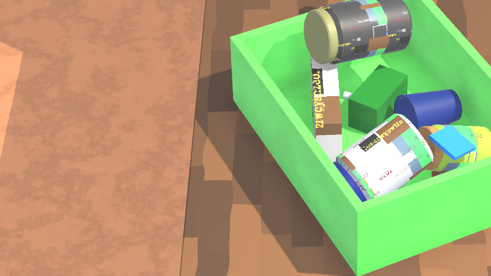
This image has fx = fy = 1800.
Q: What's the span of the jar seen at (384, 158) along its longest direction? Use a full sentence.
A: The true length of the jar seen at (384, 158), not its pixel size, is 0.12 metres.
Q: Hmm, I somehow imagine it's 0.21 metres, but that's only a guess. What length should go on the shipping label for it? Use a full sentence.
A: The longest visible dimension of the jar seen at (384, 158) is 0.12 metres.
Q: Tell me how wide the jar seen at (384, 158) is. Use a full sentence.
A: Width-wise, the jar seen at (384, 158) comes in at 0.08 metres.
